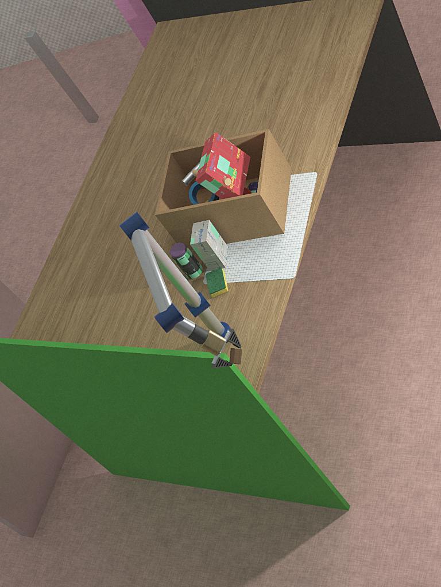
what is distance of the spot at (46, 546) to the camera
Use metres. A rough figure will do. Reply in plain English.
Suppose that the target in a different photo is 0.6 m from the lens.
It's roughly 4.2 m from the lens.
